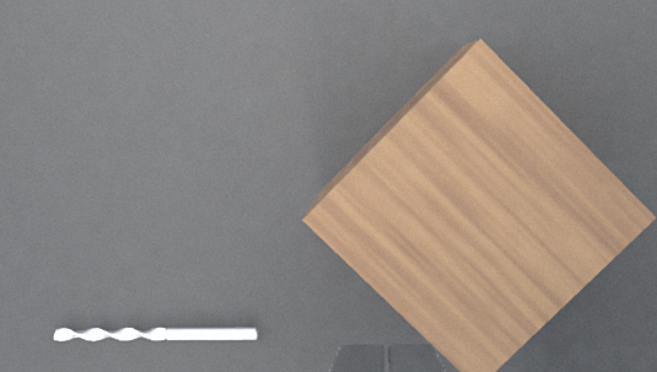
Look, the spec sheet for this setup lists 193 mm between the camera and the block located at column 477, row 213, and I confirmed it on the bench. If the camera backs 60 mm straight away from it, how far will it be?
253 mm

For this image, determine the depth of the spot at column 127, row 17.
~246 mm

